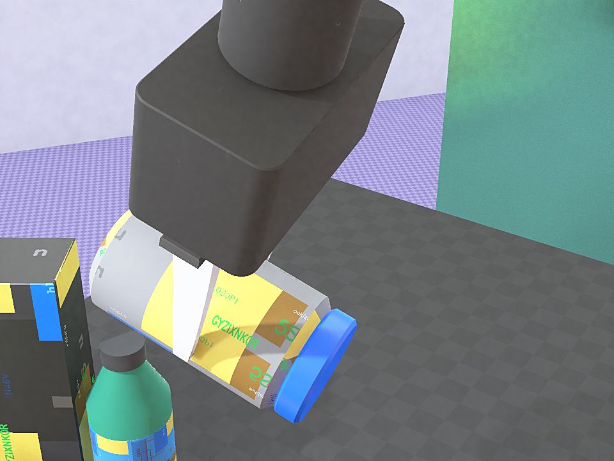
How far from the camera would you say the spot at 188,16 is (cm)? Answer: 315.7 cm
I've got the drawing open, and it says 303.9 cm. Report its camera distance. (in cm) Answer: 303.9 cm
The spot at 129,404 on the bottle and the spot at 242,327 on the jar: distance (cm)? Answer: 19.1 cm
